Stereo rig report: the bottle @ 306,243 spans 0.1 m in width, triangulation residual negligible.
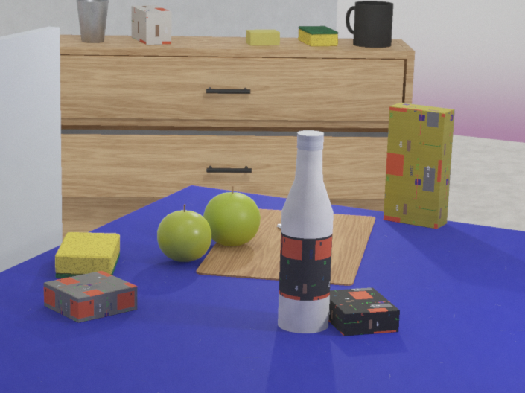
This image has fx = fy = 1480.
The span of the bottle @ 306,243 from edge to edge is 0.1 m.
